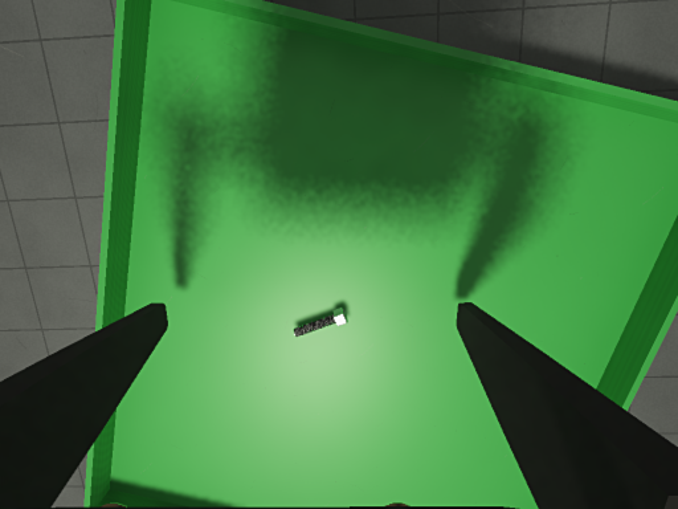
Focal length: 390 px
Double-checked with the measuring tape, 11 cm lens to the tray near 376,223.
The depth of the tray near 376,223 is 11 cm.
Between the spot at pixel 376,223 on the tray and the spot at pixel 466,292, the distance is 3 cm.
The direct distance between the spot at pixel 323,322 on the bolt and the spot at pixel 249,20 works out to 8 cm.
